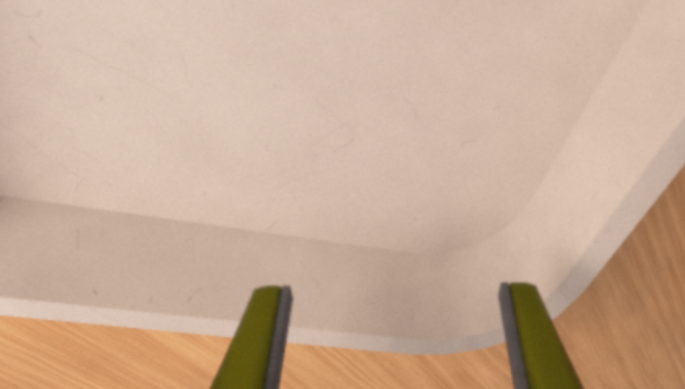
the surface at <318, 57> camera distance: 126 millimeters
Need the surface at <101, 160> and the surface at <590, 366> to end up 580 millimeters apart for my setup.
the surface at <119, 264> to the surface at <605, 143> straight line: 124 millimeters
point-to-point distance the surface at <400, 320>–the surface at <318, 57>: 75 millimeters
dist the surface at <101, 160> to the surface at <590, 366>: 199 millimeters
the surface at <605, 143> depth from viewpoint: 122 millimeters
